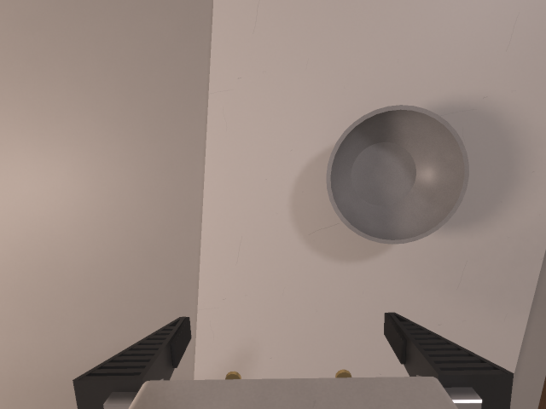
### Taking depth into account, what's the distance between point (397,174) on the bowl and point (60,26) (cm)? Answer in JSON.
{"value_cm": 29}

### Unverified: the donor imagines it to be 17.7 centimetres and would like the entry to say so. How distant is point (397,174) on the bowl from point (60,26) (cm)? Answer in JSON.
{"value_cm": 29}

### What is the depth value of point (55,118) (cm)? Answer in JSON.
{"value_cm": 24.7}

